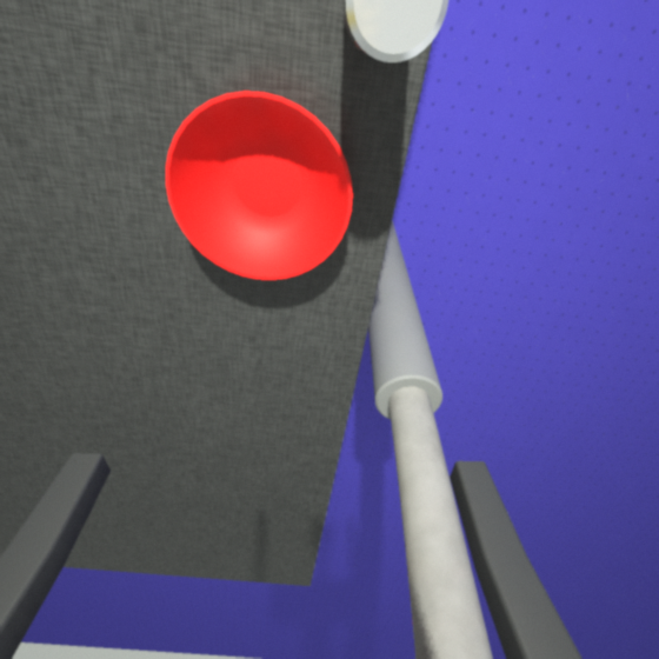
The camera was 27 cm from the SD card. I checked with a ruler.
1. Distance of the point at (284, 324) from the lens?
about 48.8 cm
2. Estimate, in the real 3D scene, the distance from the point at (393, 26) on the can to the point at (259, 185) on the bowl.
about 20.5 cm
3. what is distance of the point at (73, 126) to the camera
about 36.3 cm
